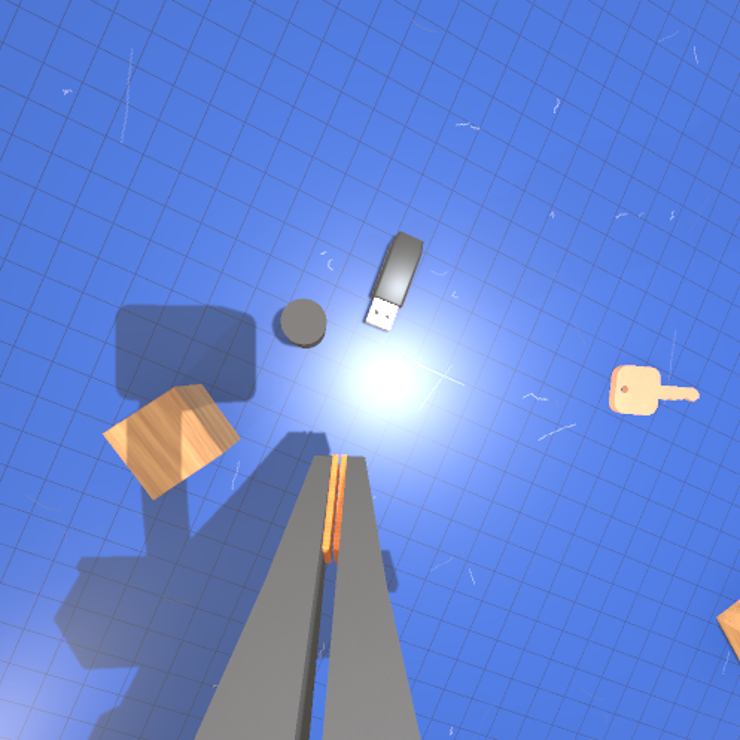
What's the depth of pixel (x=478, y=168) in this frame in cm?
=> 17.5 centimeters
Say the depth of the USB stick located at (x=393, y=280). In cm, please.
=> 16.1 centimeters
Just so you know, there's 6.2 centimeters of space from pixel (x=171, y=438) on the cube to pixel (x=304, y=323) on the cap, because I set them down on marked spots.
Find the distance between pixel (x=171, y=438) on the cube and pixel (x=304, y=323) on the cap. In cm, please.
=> 6.2 centimeters
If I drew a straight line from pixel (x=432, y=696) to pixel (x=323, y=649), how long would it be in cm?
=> 5.9 centimeters
